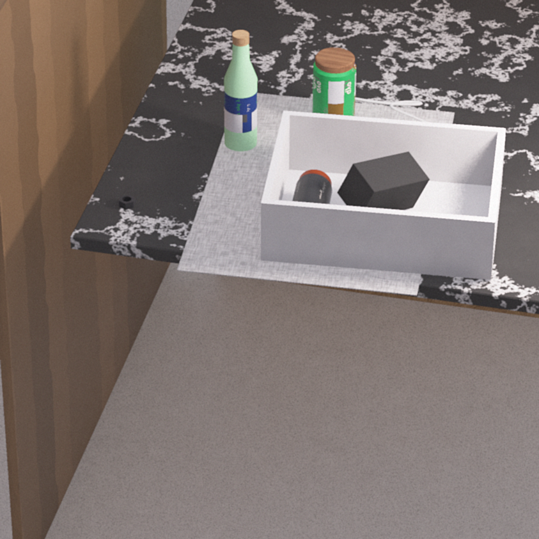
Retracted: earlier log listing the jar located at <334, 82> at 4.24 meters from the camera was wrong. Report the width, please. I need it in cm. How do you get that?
Distance from the camera ≈ 466.0 cm
Endpoints: (313, 80), (355, 82)
Span in the image = √((355 − 313)² + (82 − 80)²) = 42 px
Focal length ≈ 2530 px
Physical span = distance from the camera × span in the image ÷ focal length = 466.0 × 42 ÷ 2530 = 7.7 cm
